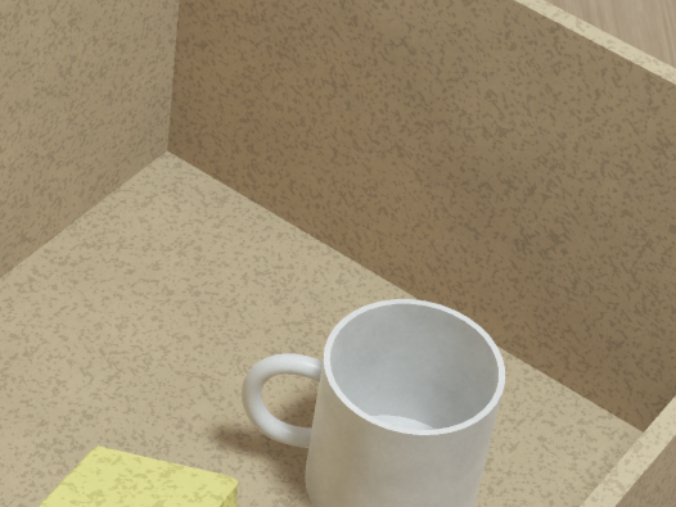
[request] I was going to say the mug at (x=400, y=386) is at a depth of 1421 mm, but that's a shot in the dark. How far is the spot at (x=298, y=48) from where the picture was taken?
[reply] 1138 mm
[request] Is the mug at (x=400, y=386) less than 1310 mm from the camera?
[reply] Yes
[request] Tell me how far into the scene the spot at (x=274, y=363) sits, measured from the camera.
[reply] 1043 mm
